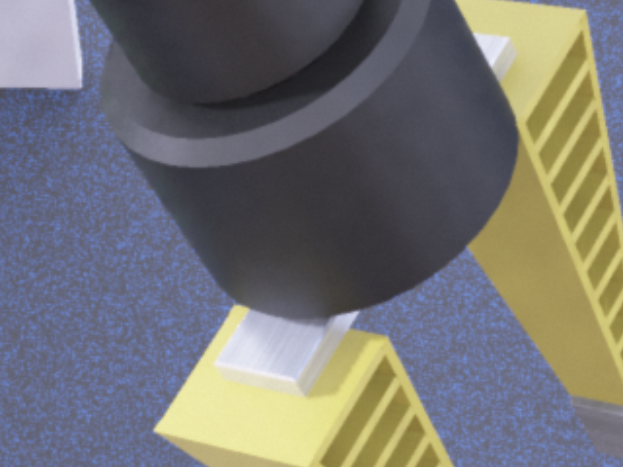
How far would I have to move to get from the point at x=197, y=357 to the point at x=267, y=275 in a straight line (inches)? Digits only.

53

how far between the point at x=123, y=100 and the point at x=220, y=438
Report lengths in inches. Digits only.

2.7

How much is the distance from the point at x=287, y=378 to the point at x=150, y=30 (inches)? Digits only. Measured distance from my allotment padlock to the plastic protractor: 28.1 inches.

3.1

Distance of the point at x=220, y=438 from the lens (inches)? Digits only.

22

